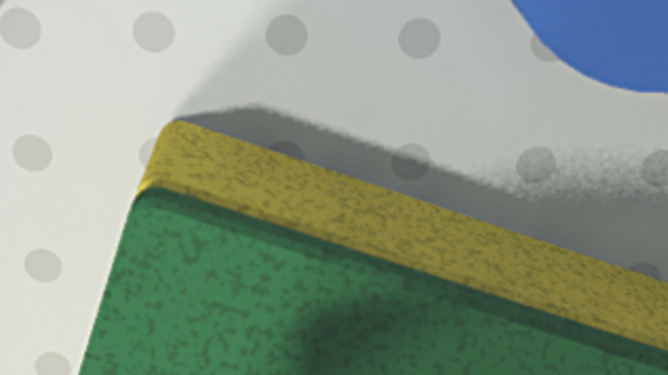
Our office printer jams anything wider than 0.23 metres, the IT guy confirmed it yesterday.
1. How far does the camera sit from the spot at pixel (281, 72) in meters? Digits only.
0.17
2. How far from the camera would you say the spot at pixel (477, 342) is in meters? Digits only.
0.15
